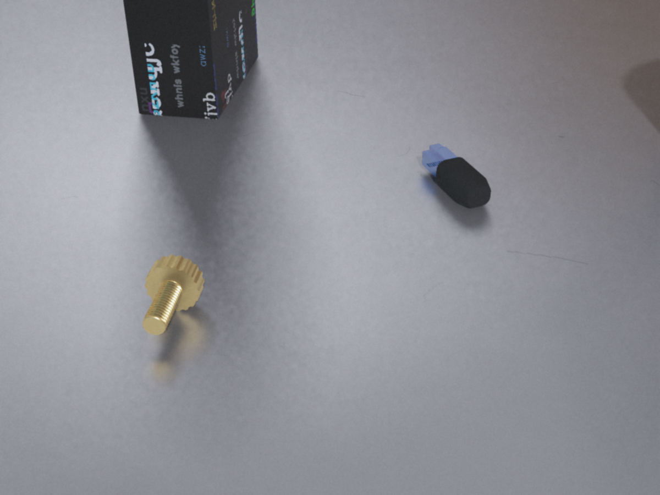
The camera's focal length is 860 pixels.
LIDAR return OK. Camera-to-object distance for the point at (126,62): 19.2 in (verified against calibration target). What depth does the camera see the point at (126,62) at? 19.2 in
